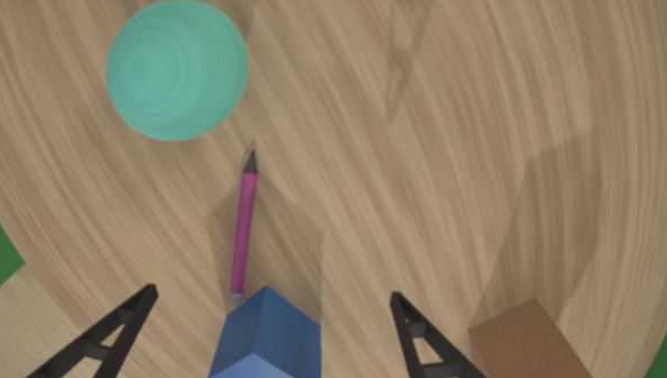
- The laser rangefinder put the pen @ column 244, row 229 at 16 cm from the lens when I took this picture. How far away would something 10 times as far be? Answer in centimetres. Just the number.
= 160
